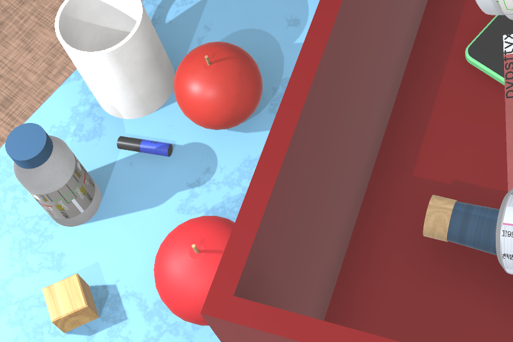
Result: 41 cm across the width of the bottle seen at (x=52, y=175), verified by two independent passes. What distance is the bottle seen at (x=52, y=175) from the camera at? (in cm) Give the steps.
41 cm can't be right, so I'll go by the picture.
True size ~ 4.1 cm
Edge pixels: (28, 191), (75, 156)
Size in the image = sqrt((75 - 28)**2 + (191 - 156)**2) = 59 px
Focal length ~ 1000 px
Distance = focal length * true size / size in the image = 1000 * 4.1 / 59 = 69.5 cm
